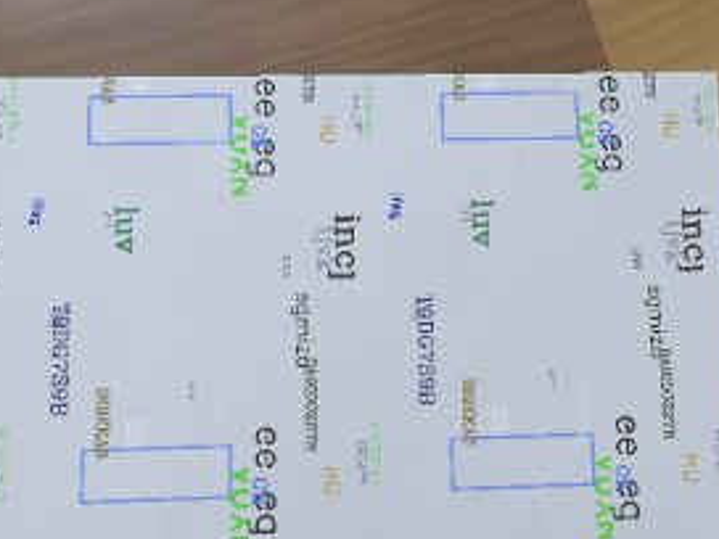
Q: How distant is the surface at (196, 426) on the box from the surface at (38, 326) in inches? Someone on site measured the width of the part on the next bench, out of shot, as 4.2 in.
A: 1.1 in.
